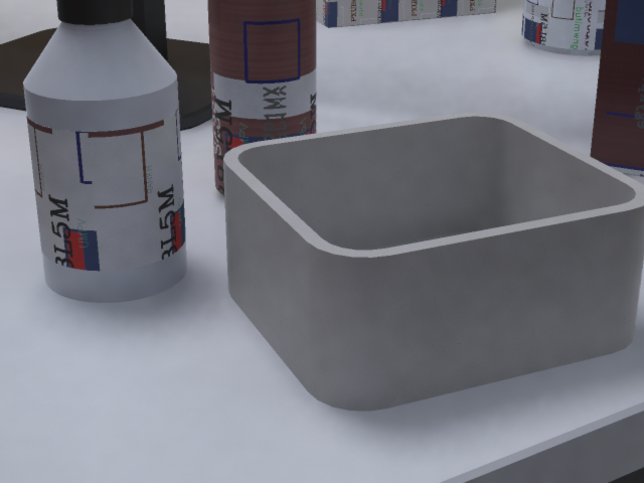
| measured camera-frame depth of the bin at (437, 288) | 39.4 centimetres. |
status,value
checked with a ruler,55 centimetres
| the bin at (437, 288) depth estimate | 55 centimetres. |
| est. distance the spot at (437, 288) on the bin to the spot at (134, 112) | 20.2 centimetres. |
